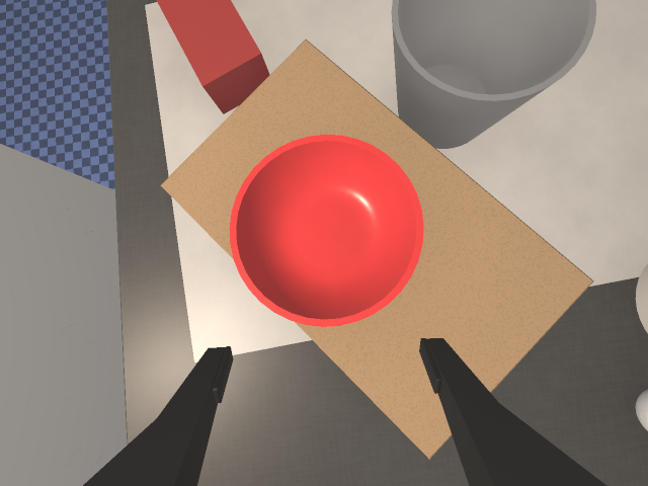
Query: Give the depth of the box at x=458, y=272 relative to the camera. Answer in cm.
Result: 16.4 cm
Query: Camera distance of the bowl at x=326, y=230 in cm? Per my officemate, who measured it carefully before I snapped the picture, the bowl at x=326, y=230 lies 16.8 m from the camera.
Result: That 16.8 m doesn't fit this picture. I'd estimate 16.8 cm.
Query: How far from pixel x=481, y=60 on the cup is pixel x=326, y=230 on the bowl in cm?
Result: 16.6 cm
